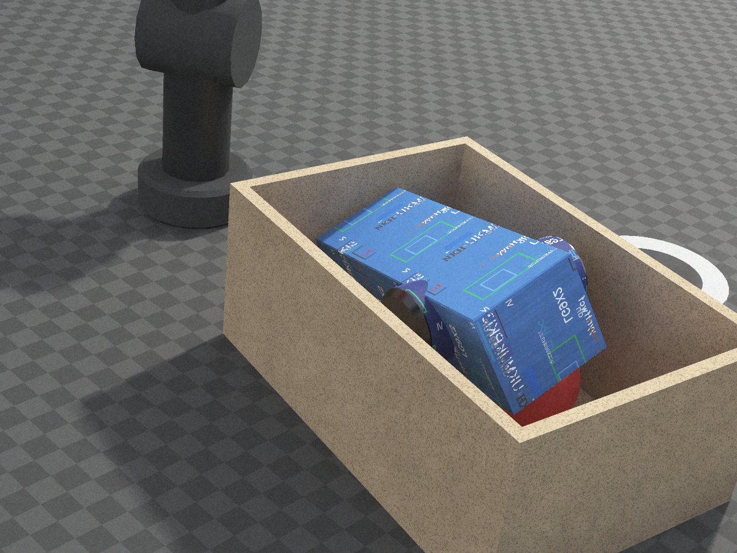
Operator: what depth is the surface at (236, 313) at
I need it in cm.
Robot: 83.6 cm.
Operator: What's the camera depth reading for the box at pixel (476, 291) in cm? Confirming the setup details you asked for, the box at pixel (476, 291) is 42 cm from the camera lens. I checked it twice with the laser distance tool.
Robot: The answer is 42 cm.
